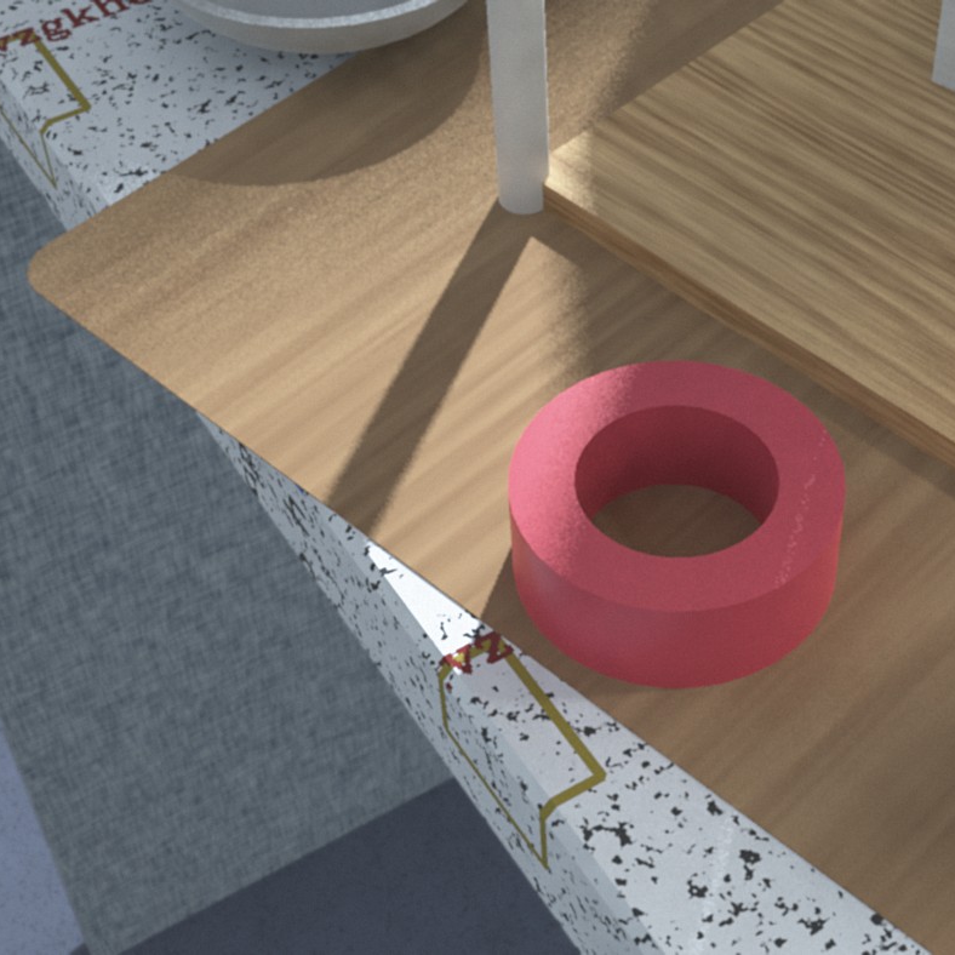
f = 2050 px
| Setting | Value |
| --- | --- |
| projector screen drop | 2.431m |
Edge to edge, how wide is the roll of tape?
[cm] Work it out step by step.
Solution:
Distance from the camera ≈ 31.2 cm
Edge pixels: (510, 524), (841, 524)
Apparent size = 841 - 510 = 331 px
Real size = distance from the camera × apparent size / focal length = 31.2 × 331 / 2050 = 5.0 cm
